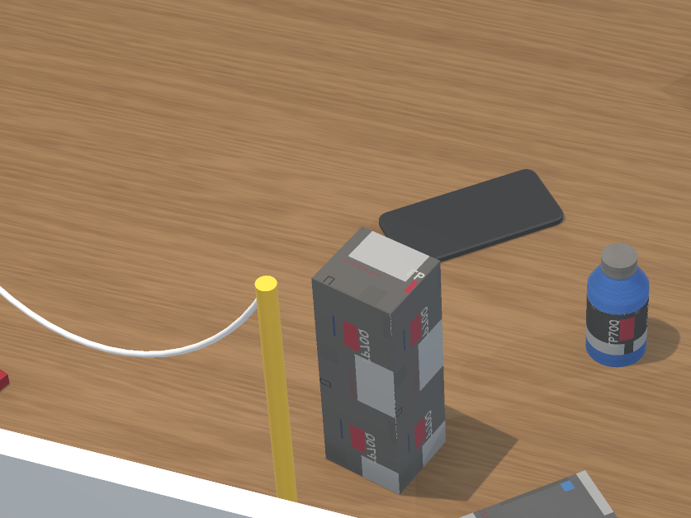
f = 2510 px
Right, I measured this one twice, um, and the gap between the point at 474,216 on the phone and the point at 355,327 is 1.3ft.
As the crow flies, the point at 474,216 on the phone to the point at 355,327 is 1.3ft.
